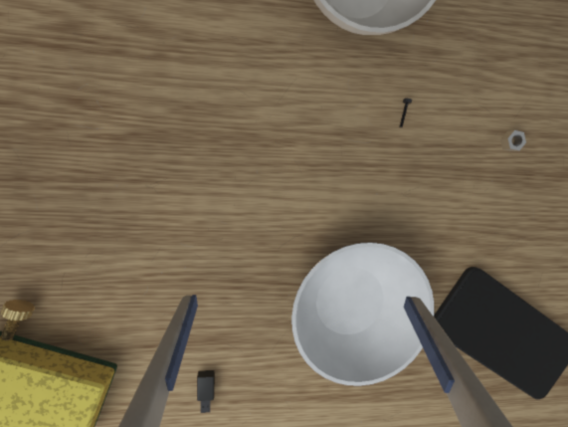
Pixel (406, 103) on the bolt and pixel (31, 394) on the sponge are 0.364 meters apart.
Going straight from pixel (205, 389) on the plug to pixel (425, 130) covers 0.29 meters.
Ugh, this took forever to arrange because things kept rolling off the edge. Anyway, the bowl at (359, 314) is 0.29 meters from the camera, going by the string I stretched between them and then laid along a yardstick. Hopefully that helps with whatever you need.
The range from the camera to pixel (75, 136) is 0.242 meters.
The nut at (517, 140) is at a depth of 0.298 meters.
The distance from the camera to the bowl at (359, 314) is 0.29 meters.
